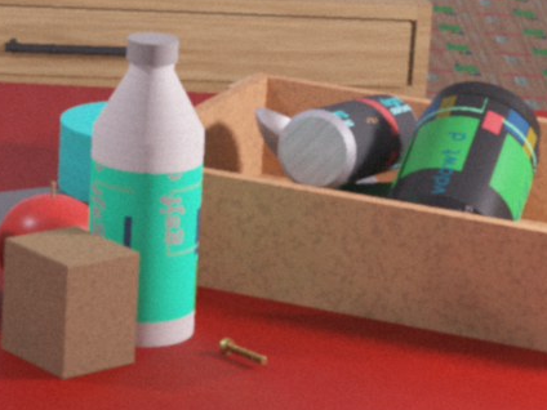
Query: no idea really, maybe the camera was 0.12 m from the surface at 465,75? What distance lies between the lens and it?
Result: Approximately 4.9 m.
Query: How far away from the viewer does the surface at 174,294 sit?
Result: That's 1.66 m.
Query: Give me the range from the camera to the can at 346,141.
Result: About 1.77 m.
